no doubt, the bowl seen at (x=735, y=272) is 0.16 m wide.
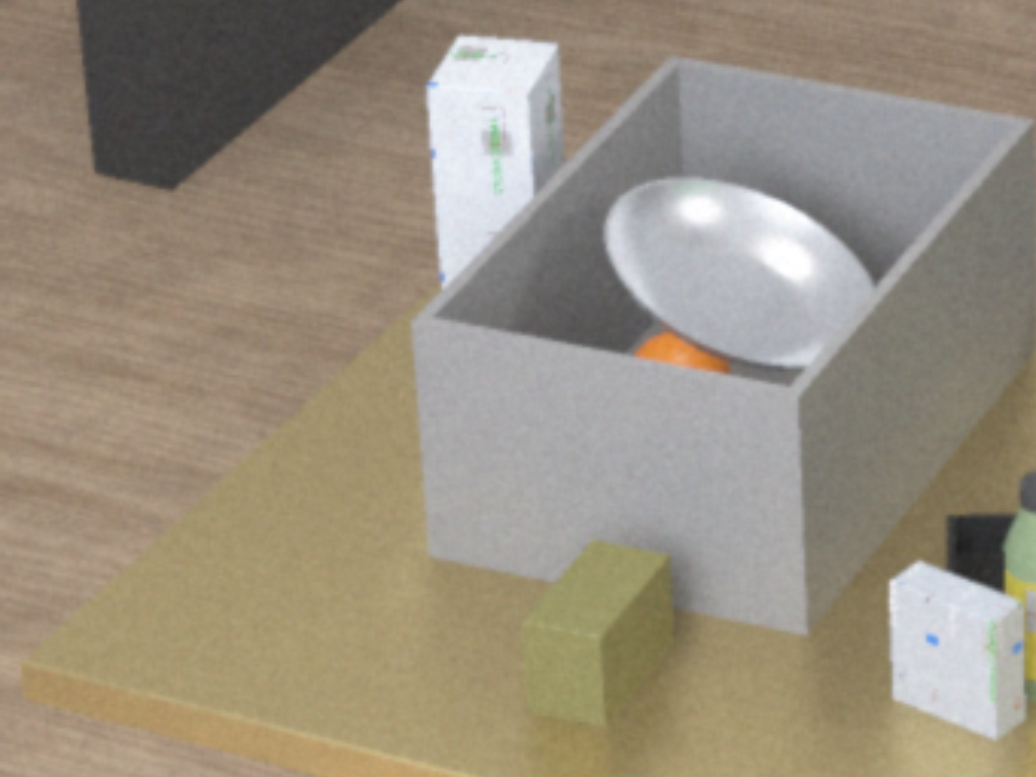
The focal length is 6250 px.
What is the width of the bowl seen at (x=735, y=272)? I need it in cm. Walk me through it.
Actual size = 16.0 cm (given)
Answer: 16.0 cm
